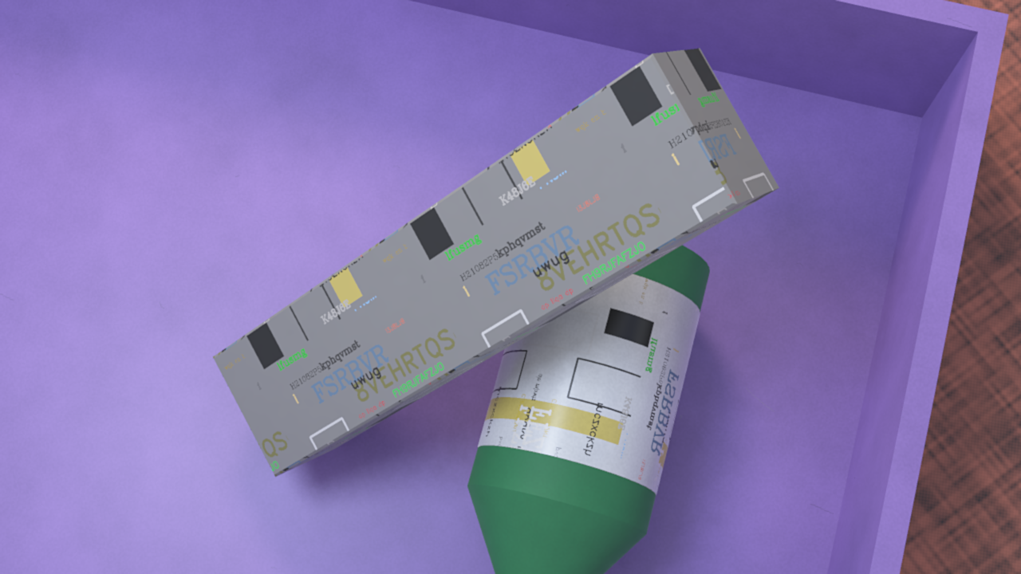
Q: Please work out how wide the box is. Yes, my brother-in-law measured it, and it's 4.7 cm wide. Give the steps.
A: Physical size = 4.7 cm (from the question)
There's nothing to calculate: the width is 4.7 cm.
